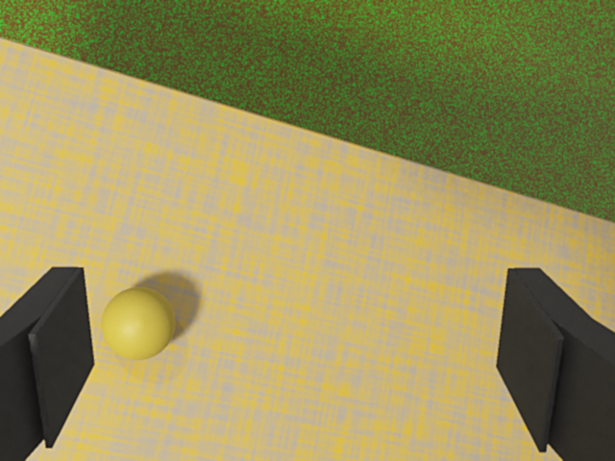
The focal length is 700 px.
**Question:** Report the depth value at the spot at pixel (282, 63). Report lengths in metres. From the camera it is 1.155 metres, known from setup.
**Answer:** 1.155 metres

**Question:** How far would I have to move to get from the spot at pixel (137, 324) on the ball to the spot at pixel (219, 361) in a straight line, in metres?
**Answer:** About 0.06 metres

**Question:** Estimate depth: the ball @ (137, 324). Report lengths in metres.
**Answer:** About 0.318 metres

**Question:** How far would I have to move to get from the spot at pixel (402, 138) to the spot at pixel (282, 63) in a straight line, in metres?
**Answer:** About 0.239 metres

